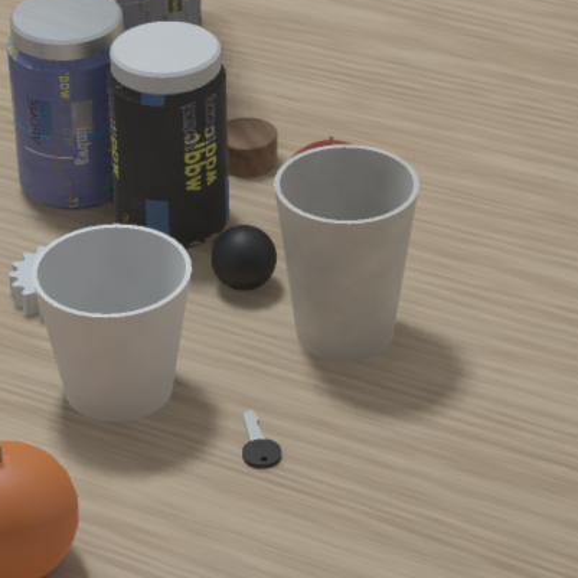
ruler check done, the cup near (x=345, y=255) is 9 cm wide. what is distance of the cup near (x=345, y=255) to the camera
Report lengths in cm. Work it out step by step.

Actual size = 9.0 cm (your figure)
Endpoints: (282, 241), (406, 263)
Size in the image = √((406 - 282)² + (263 - 241)²) = 126 px
Focal length ≈ 2150 px
Distance from the camera = focal length × actual size / size in the image = 2150 × 9.0 / 126 = 153.6 cm
